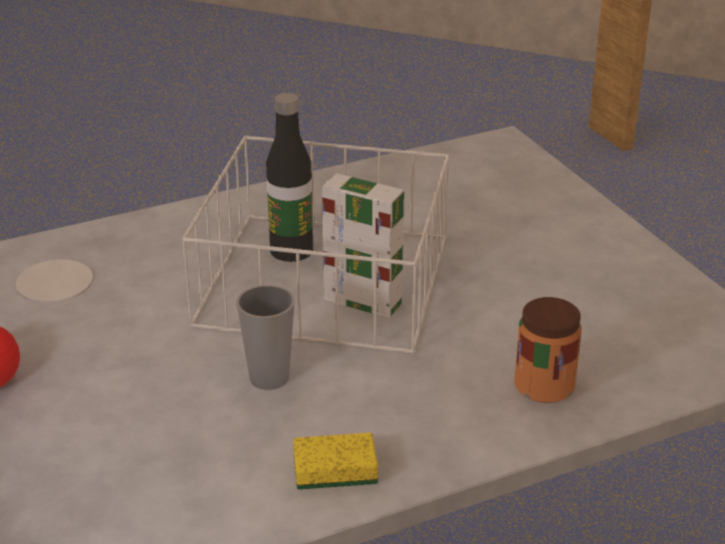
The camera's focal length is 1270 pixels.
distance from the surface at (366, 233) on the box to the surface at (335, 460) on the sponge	0.33 m
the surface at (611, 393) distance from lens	1.5 m
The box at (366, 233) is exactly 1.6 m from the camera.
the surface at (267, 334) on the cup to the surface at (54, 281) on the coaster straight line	0.4 m
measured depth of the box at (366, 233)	1.6 m
